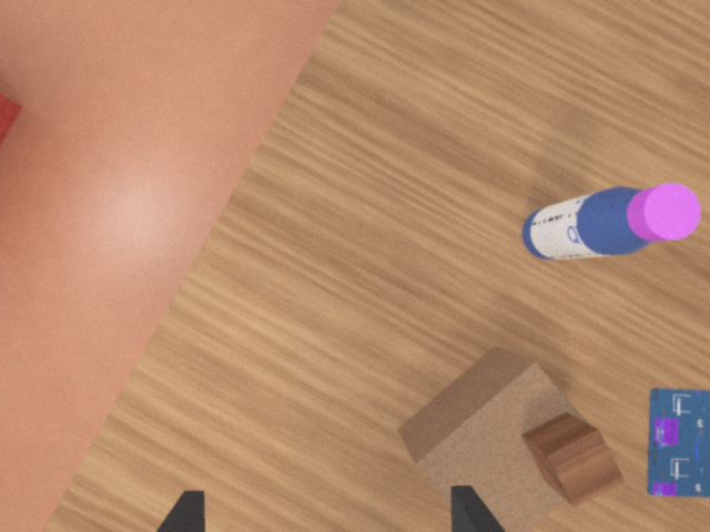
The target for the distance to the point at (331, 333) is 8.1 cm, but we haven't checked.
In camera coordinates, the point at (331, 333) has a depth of 35.7 cm.
